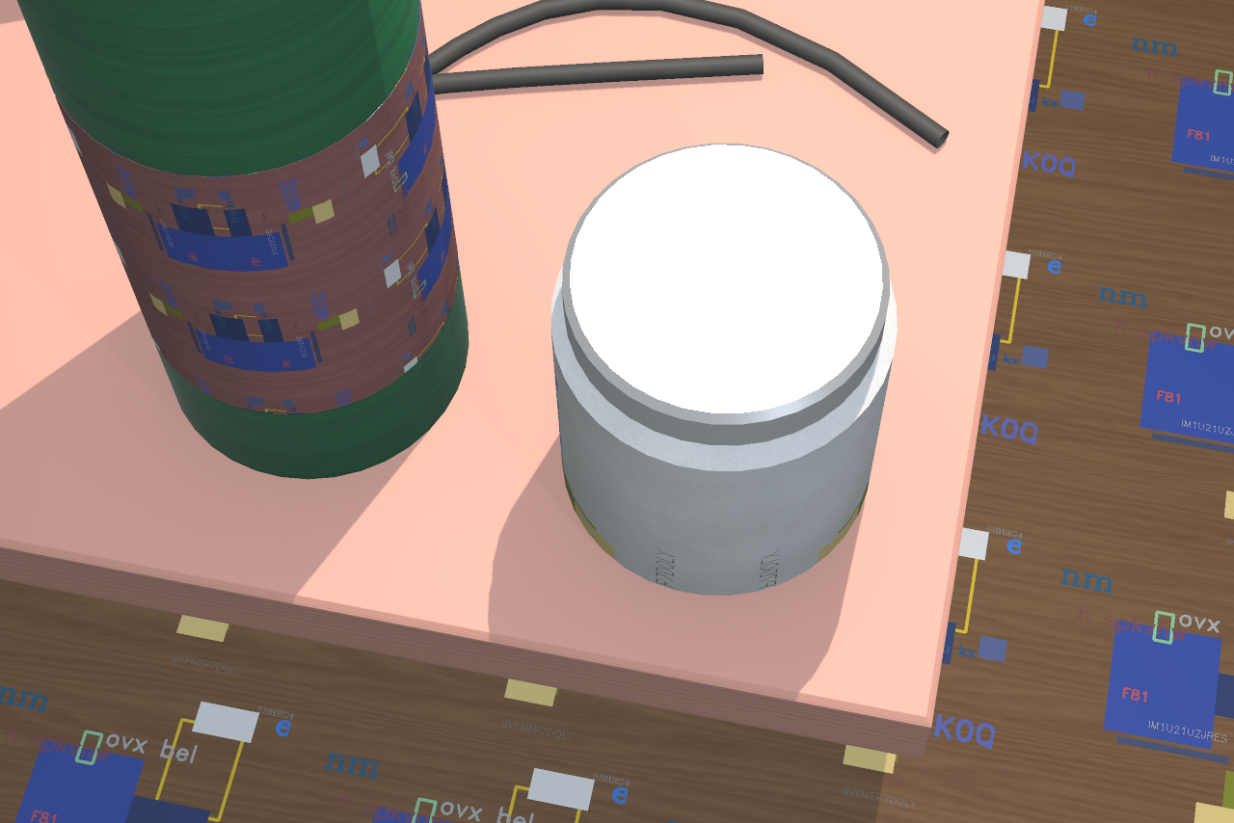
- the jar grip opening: 0.084 metres
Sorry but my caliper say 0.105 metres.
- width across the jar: 0.105 metres
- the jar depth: 0.673 metres
